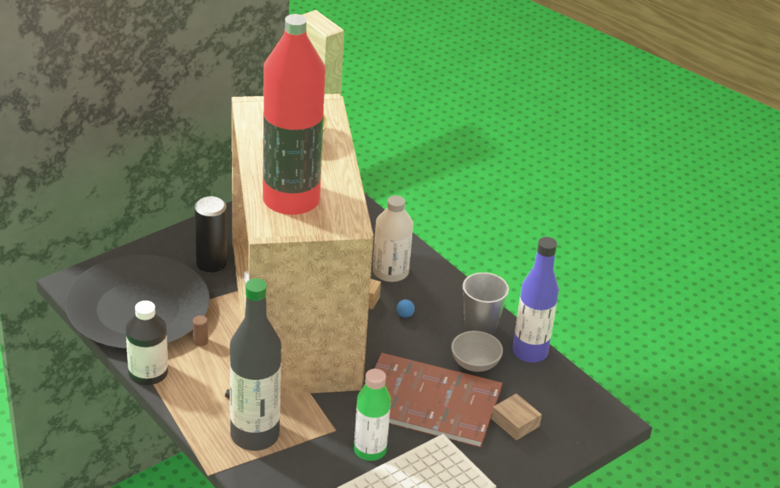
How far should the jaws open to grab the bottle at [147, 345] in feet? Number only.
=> 0.2
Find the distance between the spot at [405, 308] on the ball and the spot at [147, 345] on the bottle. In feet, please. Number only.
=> 1.5
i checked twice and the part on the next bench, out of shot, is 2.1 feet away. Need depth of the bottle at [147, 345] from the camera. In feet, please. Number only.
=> 7.8
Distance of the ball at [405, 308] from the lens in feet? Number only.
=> 8.5
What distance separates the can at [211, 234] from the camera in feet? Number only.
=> 8.5
